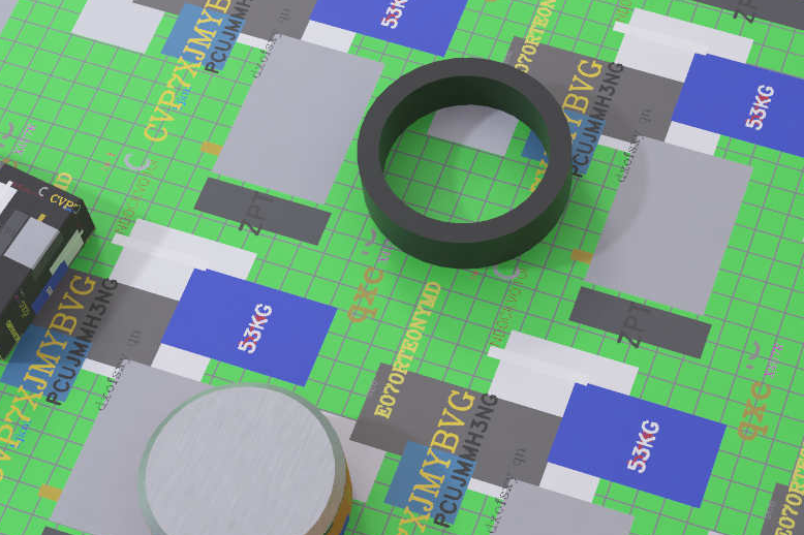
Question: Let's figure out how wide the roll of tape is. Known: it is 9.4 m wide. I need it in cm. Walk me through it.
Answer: 9.4 m can't be right, so I'll go by the picture.
Depth ~ 85.7 cm
Edges: (358, 163), (571, 163)
Size in pixels = 571 - 358 = 213 px
Focal length ~ 1940 px
True size = depth * size in pixels / focal length = 85.7 * 213 / 1940 = 9.4 cm
